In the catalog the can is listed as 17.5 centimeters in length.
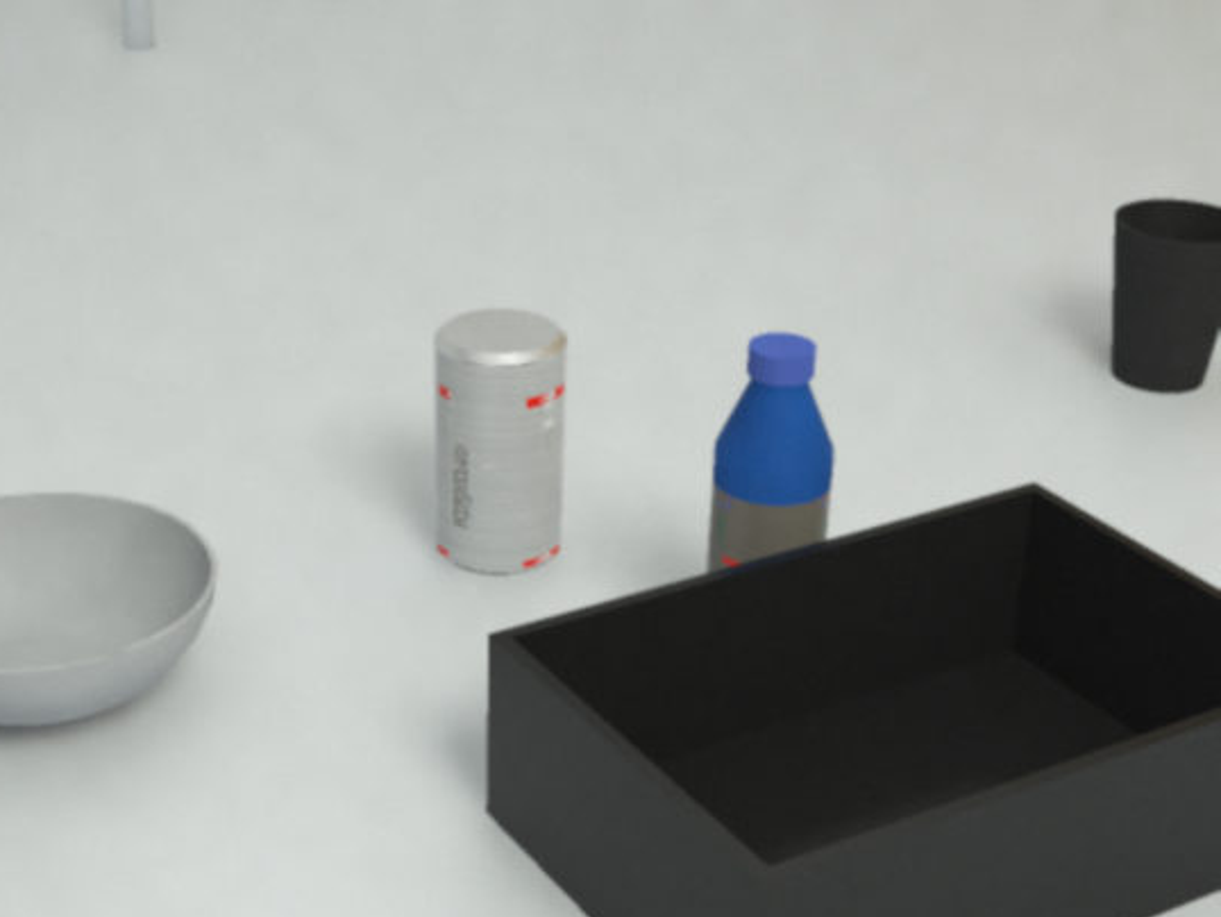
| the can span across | 8.5 centimeters |
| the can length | 17.5 centimeters |
